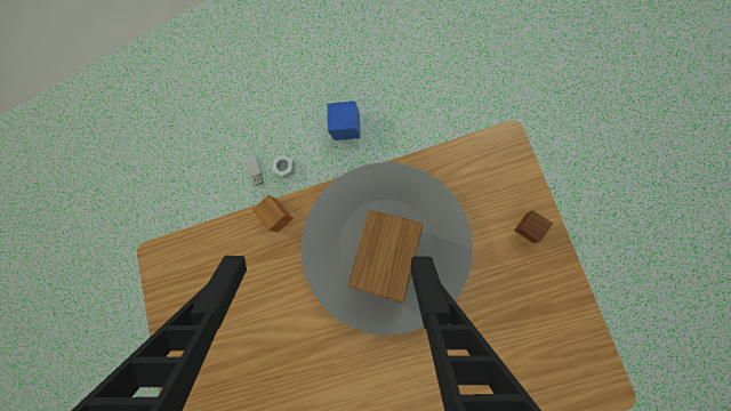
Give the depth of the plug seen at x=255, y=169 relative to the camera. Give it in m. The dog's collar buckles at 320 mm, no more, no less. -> approx. 0.462 meters
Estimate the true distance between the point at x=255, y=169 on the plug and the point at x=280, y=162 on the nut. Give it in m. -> approx. 0.035 meters
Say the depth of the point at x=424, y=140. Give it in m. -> approx. 0.444 meters
